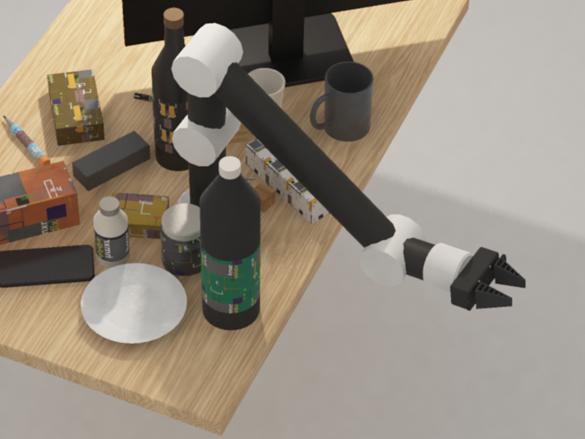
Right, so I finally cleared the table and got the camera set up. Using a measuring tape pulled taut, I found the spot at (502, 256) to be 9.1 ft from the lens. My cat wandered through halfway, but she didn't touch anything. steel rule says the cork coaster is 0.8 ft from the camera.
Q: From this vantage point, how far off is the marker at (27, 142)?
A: 9.9 ft
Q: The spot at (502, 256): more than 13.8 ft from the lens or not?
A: no
